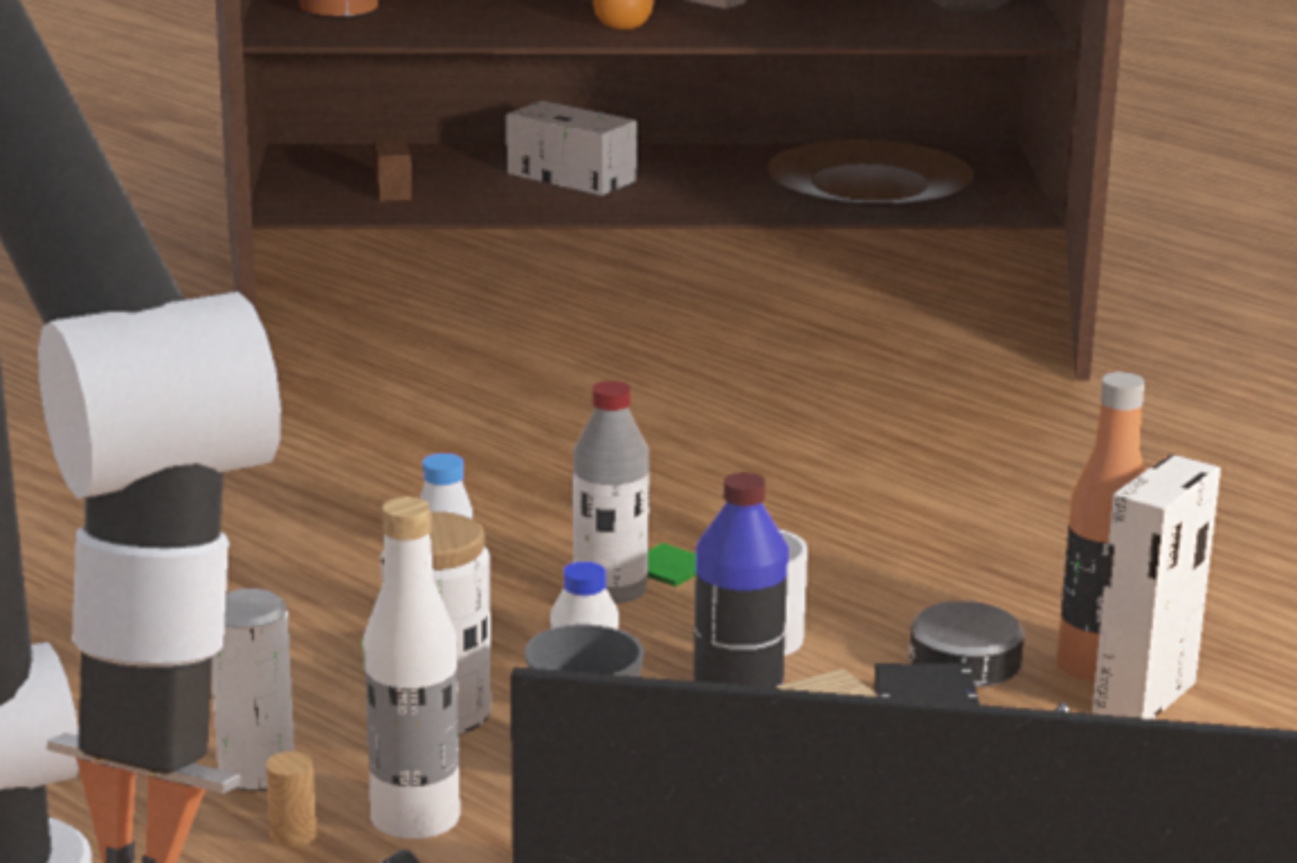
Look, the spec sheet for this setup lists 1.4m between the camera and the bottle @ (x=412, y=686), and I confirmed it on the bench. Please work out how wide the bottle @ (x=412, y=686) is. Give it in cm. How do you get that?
Depth ≈ 140.0 cm, as given
Edges: (365, 668), (455, 666)
Apparent size = √((455 - 365)² + (668 - 666)²) = 90 px
Focal length ≈ 2710 px
Real size = depth × apparent size / focal length = 140.0 × 90 / 2710 = 4.6 cm
